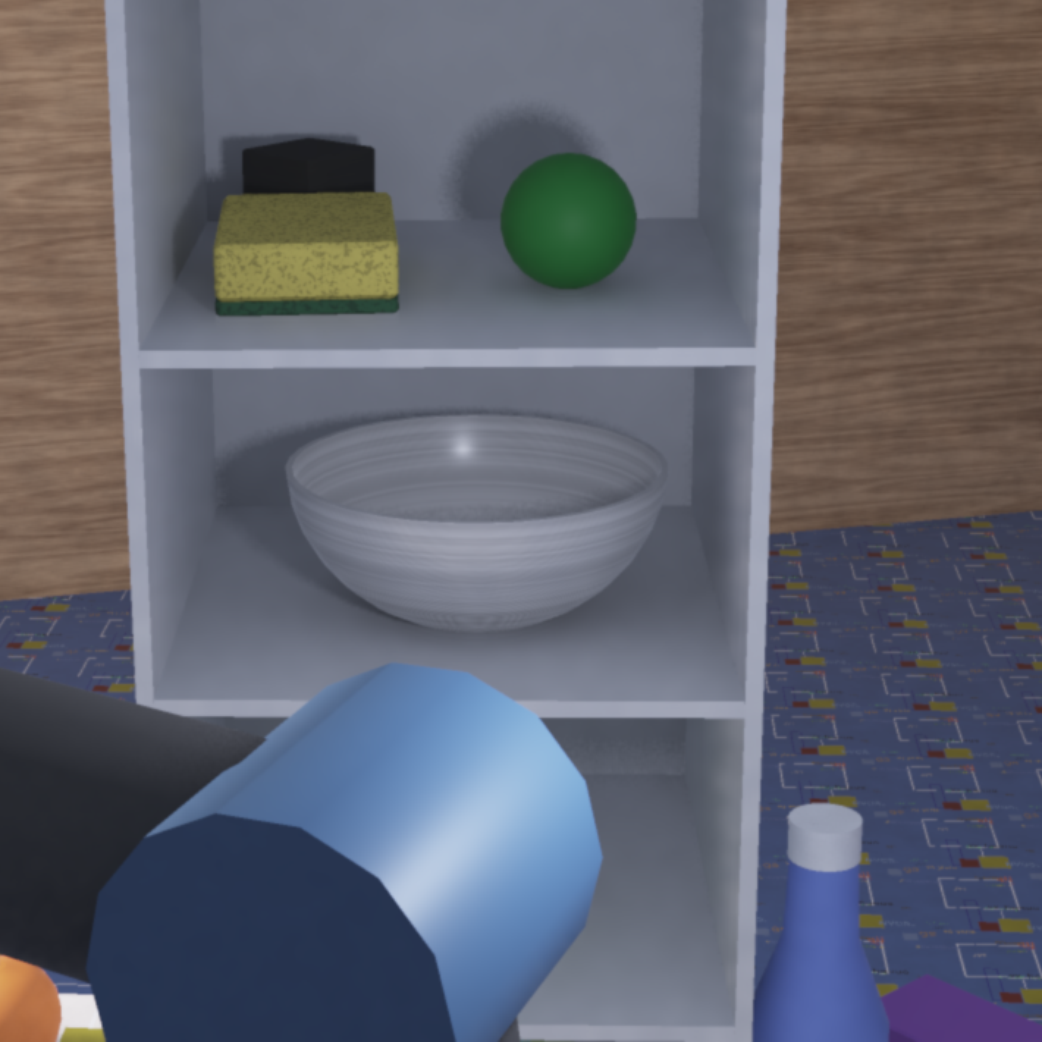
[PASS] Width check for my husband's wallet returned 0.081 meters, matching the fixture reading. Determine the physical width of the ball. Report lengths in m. 0.055 meters
